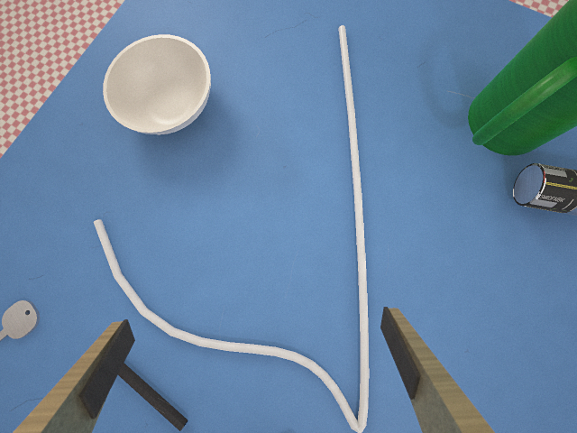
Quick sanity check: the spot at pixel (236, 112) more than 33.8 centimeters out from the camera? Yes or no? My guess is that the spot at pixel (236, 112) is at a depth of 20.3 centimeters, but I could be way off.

No.

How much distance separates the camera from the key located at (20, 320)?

24 centimeters.

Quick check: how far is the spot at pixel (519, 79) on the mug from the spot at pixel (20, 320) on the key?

41.2 centimeters.

